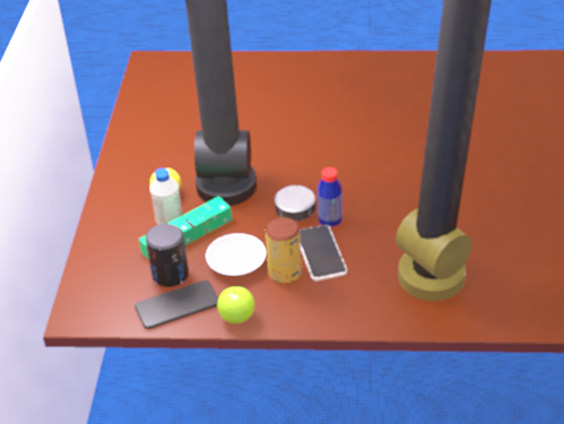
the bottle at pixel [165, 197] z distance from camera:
2.2 m
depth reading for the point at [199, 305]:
2 m
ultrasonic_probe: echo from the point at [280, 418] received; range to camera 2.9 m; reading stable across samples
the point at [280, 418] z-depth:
2.9 m
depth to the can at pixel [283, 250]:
2 m
